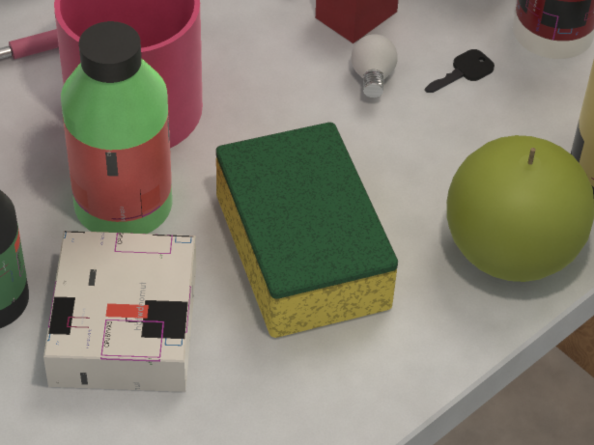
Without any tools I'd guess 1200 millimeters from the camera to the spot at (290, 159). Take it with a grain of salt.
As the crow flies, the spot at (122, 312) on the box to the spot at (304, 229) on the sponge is 102 millimeters.
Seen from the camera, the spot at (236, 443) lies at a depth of 757 millimeters.
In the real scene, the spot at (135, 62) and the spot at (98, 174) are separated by 69 millimeters, point to point.
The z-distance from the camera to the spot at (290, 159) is 823 millimeters.
